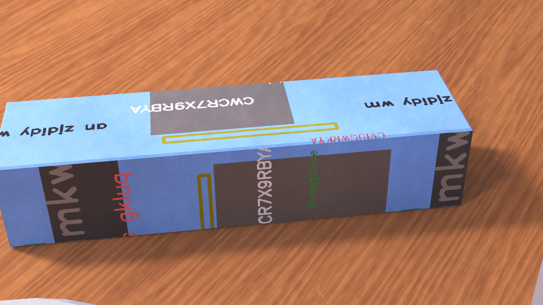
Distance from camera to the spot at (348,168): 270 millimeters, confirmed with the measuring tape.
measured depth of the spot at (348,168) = 270 millimeters.
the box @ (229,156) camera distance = 261 millimeters.
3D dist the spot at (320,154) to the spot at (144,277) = 68 millimeters.
